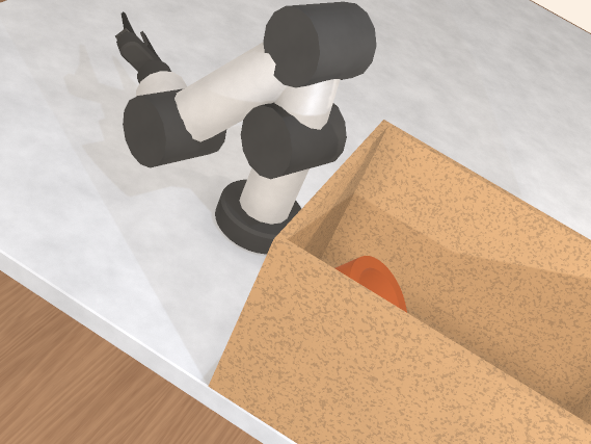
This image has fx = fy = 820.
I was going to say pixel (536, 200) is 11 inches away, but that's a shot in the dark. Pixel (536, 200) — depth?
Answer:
Roughly 55.8 inches.
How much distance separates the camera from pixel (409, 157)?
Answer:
Roughly 38.5 inches.
